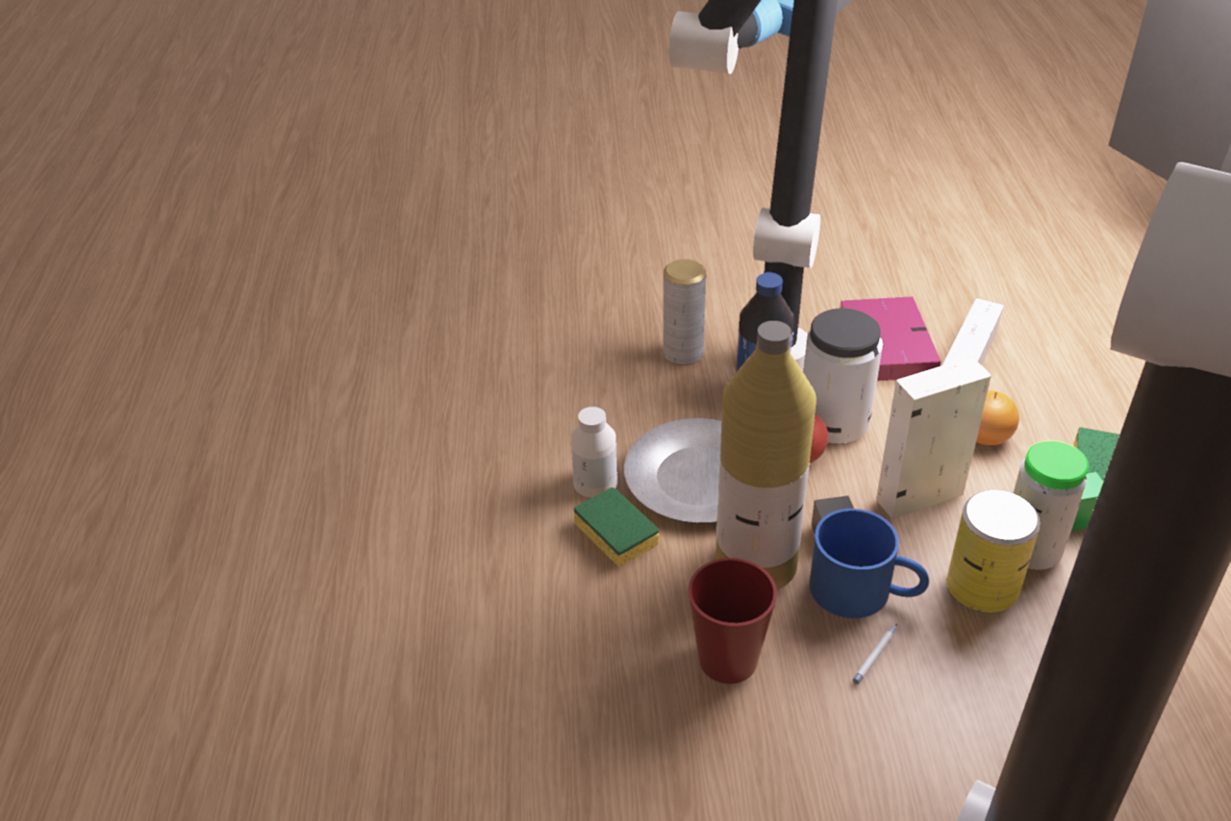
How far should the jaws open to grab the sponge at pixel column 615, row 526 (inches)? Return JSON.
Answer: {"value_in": 2.4}
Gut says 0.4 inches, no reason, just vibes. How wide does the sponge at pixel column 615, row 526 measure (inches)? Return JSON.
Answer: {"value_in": 2.4}
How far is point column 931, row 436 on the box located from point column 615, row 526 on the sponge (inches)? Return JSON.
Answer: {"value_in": 13.7}
